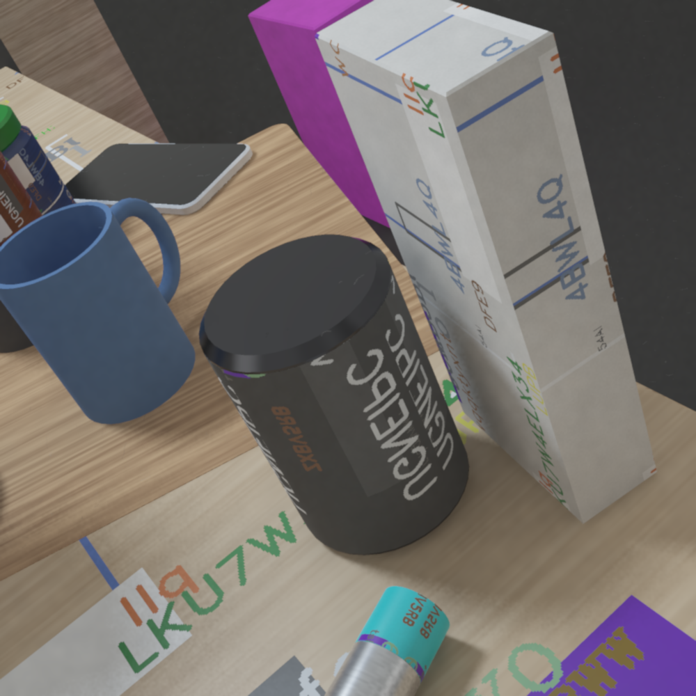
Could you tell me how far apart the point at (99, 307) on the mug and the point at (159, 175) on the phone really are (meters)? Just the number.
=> 0.26
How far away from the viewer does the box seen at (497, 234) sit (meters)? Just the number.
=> 0.28
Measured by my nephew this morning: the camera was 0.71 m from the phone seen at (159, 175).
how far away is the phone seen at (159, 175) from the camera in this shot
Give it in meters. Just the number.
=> 0.71
